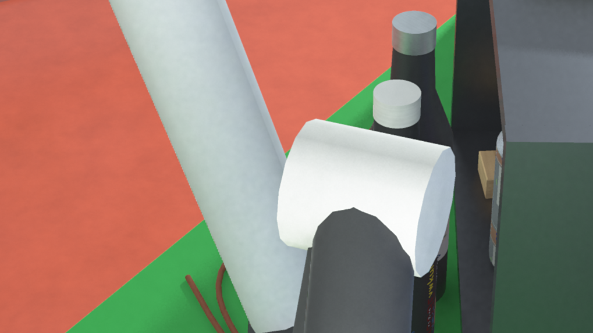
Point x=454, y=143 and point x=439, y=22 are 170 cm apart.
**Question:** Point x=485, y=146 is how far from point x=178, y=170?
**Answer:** 135.4 cm

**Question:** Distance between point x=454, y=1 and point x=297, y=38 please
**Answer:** 33.2 cm

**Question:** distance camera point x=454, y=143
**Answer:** 131 cm

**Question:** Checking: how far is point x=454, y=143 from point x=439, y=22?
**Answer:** 170 cm

